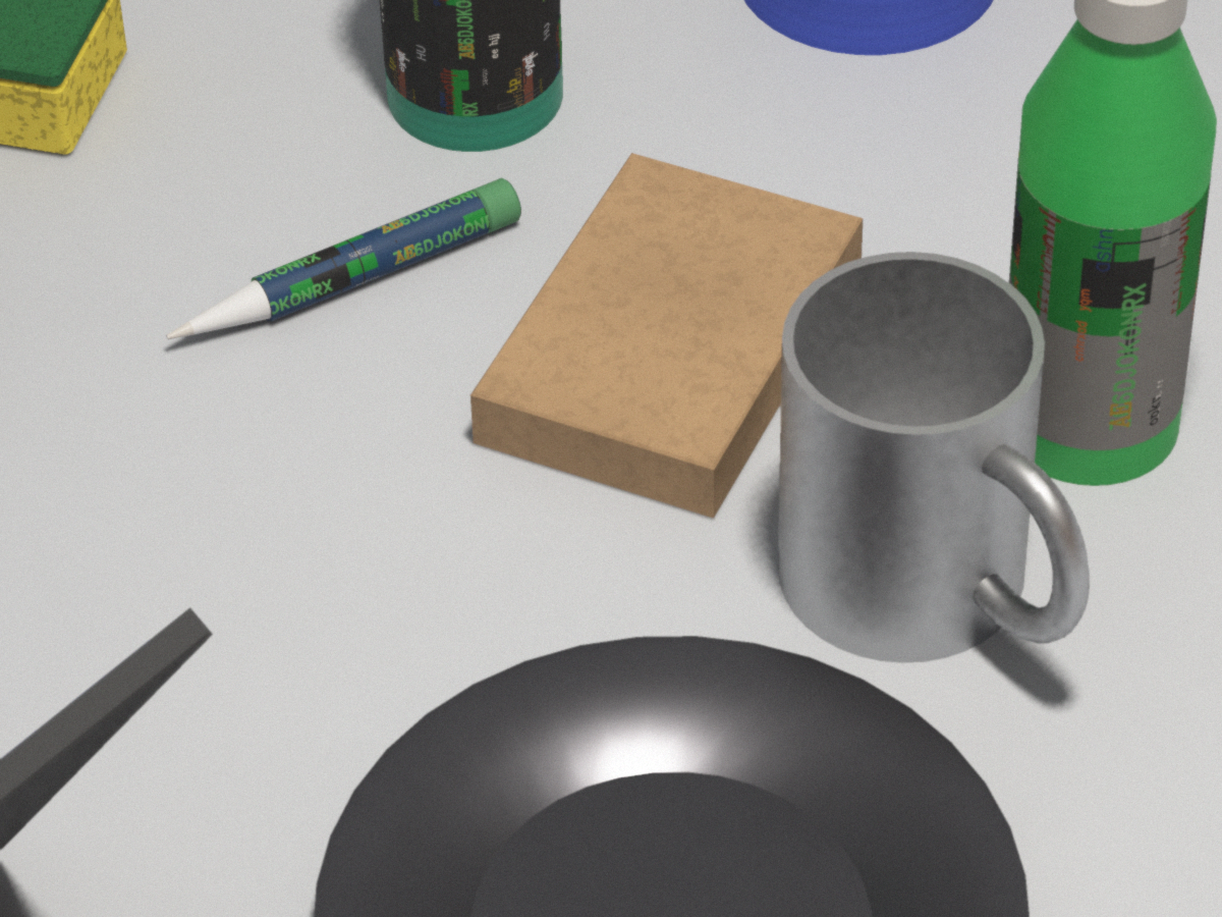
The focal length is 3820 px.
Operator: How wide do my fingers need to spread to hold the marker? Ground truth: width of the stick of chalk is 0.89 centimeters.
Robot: 1.4 centimeters
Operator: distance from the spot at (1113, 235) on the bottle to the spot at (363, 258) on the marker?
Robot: 24.9 centimeters
